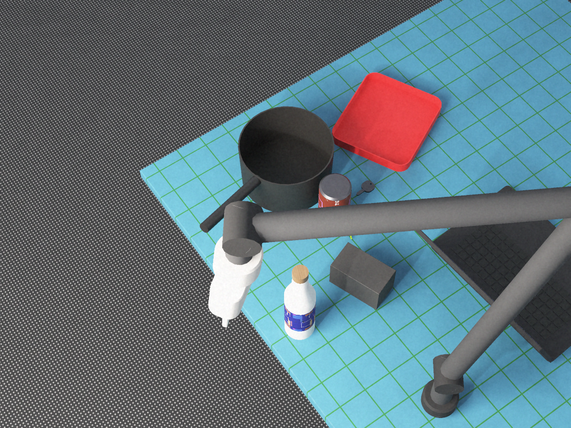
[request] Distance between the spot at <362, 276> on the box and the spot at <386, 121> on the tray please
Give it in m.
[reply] About 0.44m
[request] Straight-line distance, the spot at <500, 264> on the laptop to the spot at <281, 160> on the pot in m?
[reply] About 0.52m
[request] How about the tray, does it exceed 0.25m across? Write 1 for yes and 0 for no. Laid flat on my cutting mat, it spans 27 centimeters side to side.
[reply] 1
